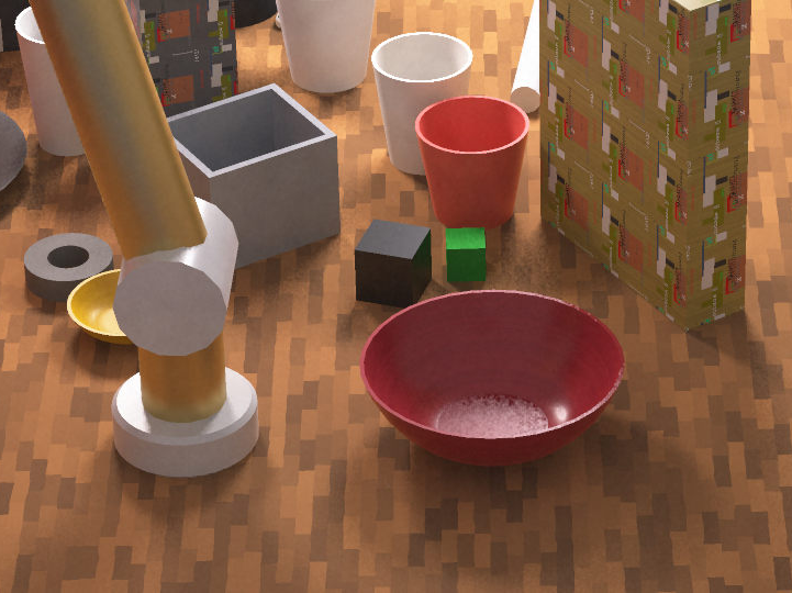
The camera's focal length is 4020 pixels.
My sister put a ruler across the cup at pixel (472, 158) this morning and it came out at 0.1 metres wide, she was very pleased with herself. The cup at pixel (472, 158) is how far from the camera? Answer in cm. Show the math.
True size ≈ 10.0 cm, as given
Endpoints: (423, 163), (522, 163)
Size in pixels = 522 − 423 = 99 px
Distance from the camera = focal length × true size / size in pixels = 4020 × 10.0 / 99 = 406.1 cm
